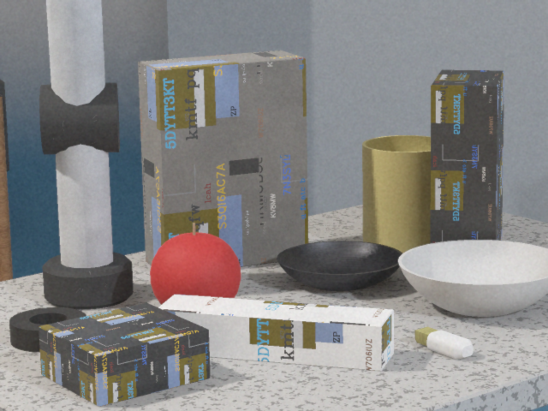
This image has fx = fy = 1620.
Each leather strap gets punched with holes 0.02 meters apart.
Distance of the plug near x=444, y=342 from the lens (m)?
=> ~1.31 meters.
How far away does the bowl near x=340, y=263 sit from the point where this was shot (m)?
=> ~1.56 meters.
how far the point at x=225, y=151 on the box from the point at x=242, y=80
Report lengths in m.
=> ~0.07 meters.
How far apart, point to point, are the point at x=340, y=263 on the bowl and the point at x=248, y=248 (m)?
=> ~0.09 meters.
